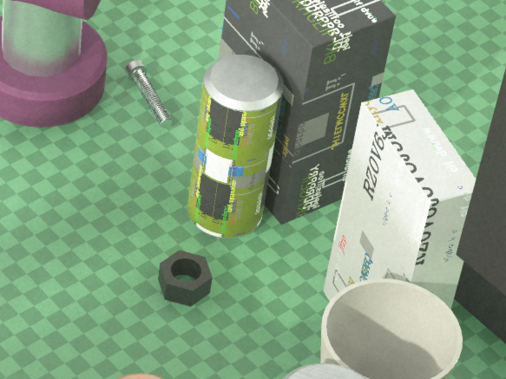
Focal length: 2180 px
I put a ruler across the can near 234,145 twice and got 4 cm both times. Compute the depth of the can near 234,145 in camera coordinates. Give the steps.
Real span = 4.0 cm, as given
Endpoints: (196, 140), (272, 152)
Span in the image = √((272 - 196)² + (152 - 140)²) = 77 px
Depth = focal length · real span / span in the image = 2180 · 4.0 / 77 = 113.2 cm
